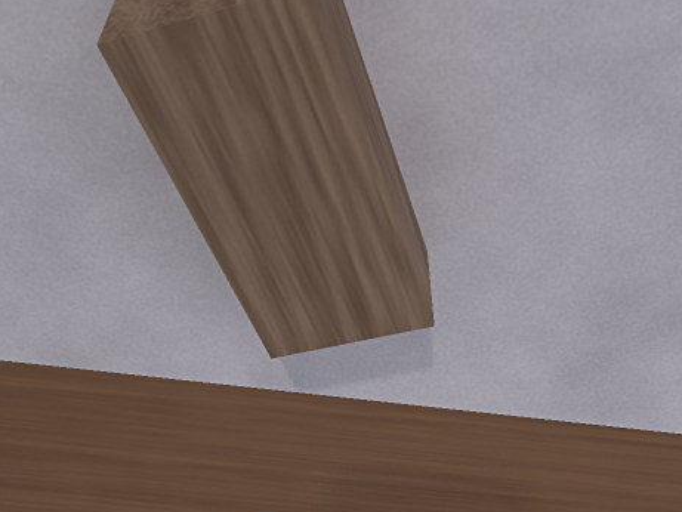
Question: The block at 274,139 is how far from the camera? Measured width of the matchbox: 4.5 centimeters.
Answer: Roughly 12.1 centimeters from the viewpoint.

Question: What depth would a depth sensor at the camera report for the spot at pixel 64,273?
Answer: Maybe 16.5 centimeters.

